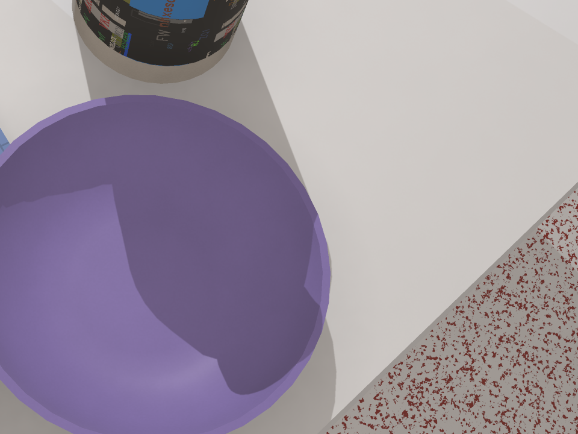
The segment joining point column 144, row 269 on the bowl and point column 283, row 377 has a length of 0.07 m.
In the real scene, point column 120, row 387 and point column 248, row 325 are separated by 0.053 m, point to point.
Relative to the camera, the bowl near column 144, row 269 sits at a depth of 0.413 m.
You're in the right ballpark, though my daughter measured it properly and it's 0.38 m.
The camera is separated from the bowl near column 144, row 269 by 0.38 m.
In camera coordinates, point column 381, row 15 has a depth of 0.447 m.
